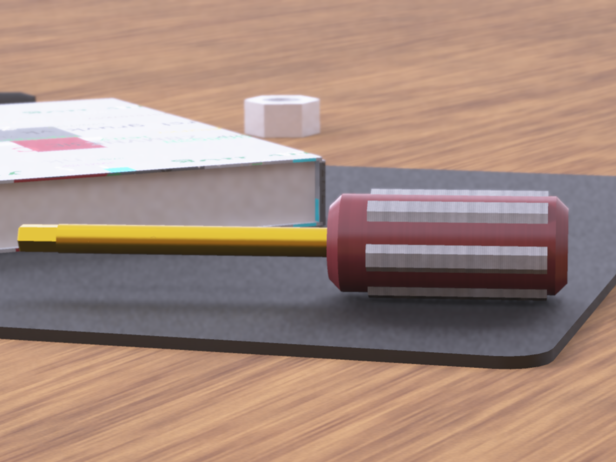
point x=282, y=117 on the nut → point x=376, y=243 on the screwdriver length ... 338 mm
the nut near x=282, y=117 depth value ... 895 mm
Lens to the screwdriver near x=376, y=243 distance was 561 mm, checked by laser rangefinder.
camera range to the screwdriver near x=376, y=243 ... 561 mm
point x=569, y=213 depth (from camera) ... 697 mm
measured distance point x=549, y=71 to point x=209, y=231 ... 592 mm
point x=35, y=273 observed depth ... 606 mm
